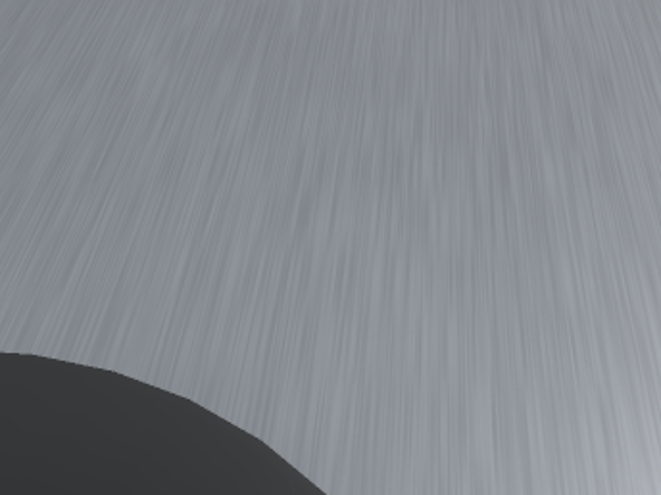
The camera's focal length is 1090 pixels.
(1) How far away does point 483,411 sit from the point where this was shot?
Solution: 0.223m
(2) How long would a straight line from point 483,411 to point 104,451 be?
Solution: 0.077m
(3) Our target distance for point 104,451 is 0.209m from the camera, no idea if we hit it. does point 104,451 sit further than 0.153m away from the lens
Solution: yes
